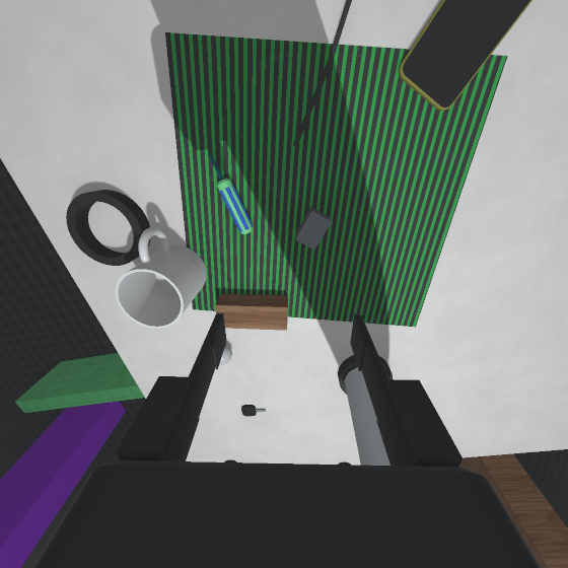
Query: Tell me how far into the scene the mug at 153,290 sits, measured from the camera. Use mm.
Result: 383
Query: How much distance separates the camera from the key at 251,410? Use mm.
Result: 518
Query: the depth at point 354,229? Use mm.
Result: 359
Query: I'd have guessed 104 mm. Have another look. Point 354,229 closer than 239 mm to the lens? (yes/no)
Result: no
